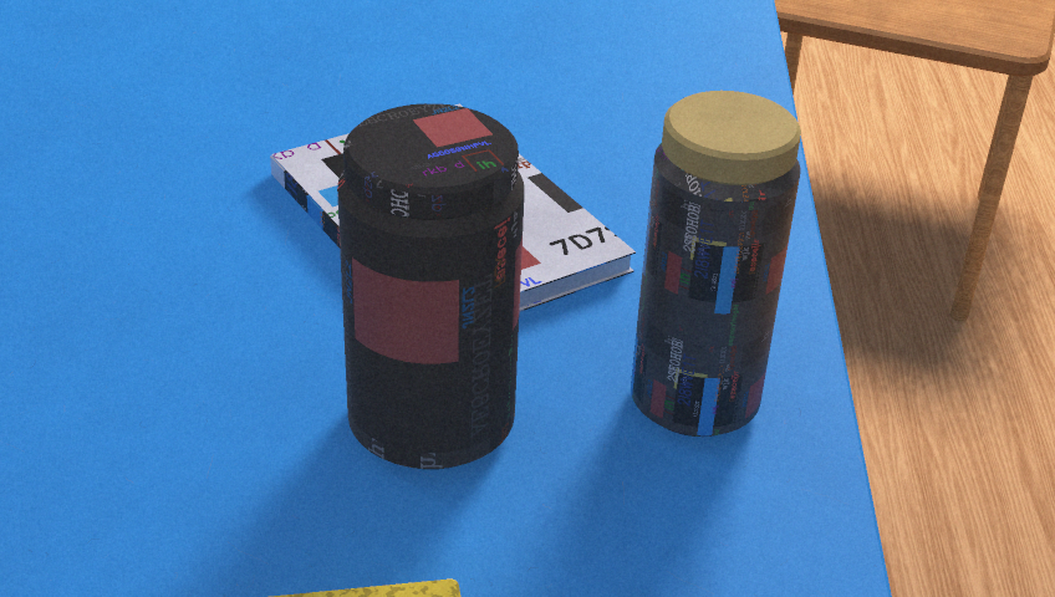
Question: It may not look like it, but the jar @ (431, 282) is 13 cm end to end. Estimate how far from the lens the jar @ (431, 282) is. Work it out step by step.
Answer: Real size = 13.0 cm (given)
Edge pixels: (431, 103), (431, 468)
Size in pixels = 468 - 103 = 365 px
Focal length ≈ 1460 px
Distance from the camera = focal length · real size / size in pixels = 1460 · 13.0 / 365 = 52.0 cm
